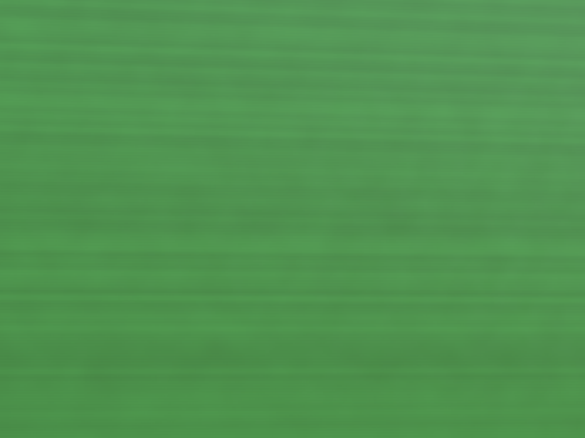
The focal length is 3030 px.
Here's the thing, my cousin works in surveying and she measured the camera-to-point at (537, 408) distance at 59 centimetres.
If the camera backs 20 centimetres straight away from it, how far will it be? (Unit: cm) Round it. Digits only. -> 79
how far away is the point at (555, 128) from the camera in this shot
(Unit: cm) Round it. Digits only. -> 59
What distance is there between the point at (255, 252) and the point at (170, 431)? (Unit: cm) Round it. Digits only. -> 4
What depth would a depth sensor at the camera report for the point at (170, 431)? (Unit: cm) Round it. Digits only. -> 57
